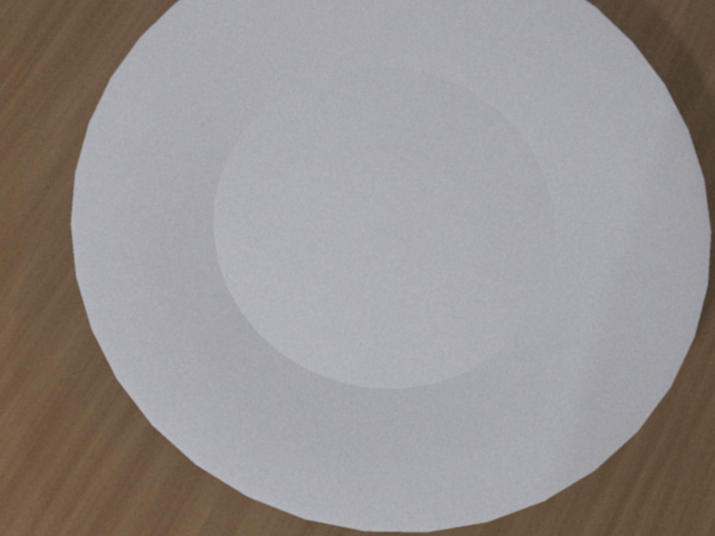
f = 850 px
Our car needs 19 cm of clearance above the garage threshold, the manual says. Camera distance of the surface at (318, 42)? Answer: around 27.6 cm
